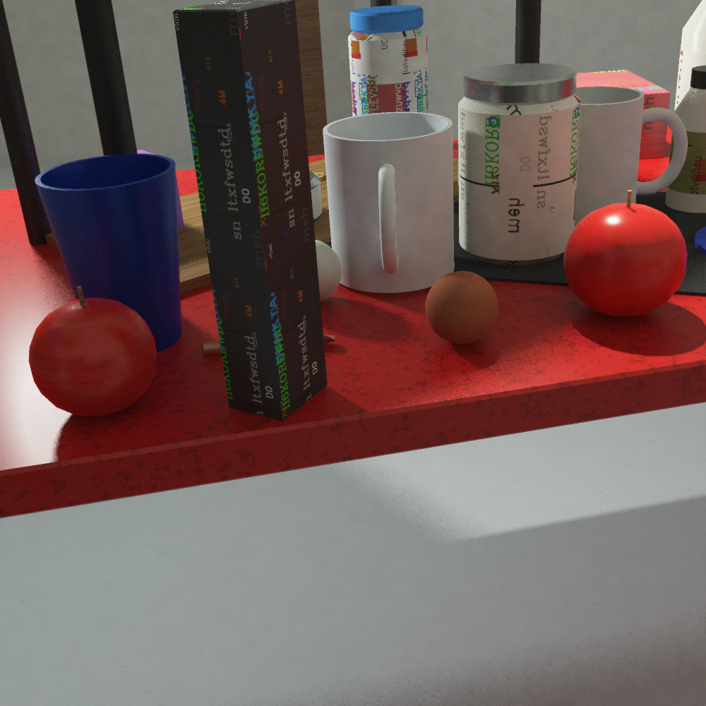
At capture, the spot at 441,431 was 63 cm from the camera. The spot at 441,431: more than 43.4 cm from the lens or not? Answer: Yes.
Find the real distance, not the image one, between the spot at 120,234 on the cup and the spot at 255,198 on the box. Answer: Straight line: 16.3 cm.
